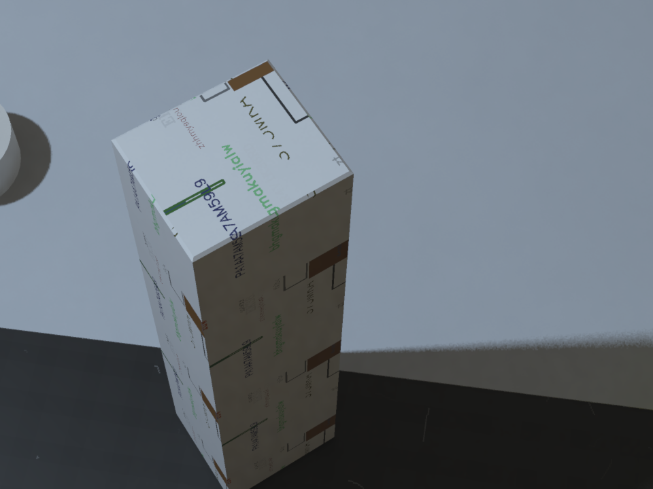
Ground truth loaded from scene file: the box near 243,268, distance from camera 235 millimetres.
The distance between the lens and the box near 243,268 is 235 millimetres.
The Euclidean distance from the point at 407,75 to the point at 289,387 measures 140 millimetres.
